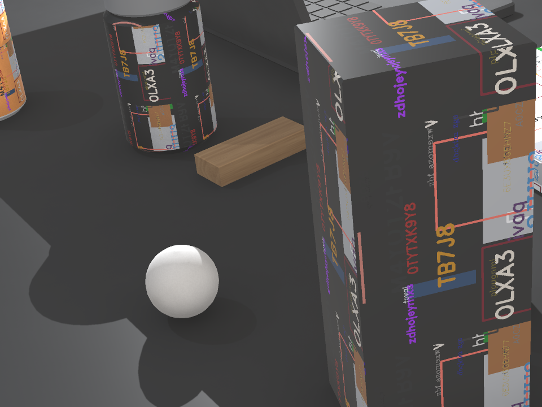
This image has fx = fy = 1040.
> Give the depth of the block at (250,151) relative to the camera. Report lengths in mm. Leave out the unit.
706
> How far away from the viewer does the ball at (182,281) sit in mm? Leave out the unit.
549
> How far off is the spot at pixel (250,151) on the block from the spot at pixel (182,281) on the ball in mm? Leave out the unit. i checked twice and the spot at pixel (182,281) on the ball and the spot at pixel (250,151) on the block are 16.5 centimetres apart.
165
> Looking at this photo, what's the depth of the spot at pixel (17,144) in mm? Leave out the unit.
737
